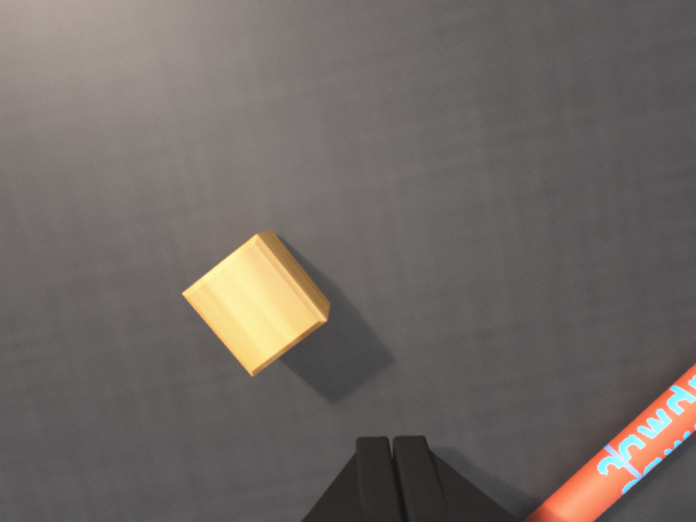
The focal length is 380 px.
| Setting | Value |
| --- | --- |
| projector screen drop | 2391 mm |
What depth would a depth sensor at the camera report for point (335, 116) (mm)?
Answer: 93 mm
